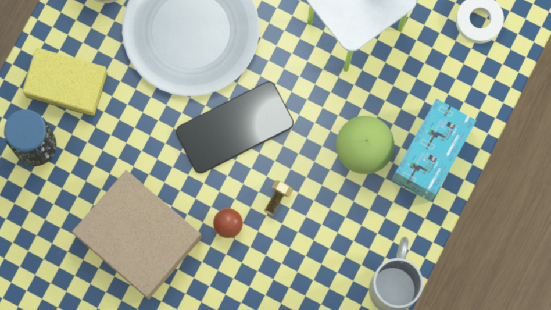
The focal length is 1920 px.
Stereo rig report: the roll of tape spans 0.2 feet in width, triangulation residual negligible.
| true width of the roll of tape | 0.2 feet |
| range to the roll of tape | 7.9 feet |
